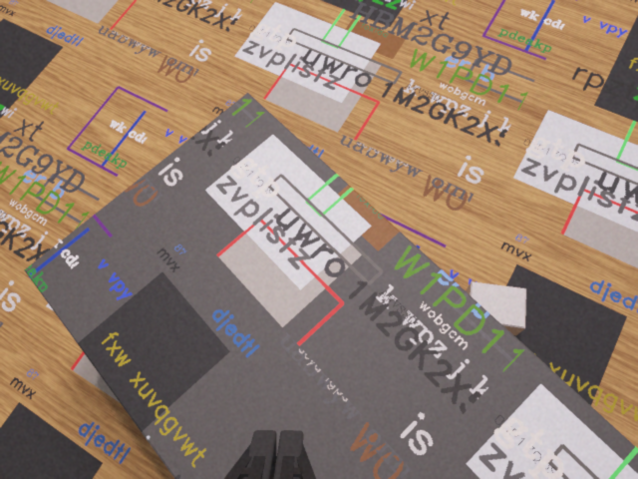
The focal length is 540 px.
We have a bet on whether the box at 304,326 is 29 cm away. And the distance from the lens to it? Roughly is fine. 22 cm
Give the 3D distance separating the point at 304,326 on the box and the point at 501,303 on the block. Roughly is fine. 12 cm
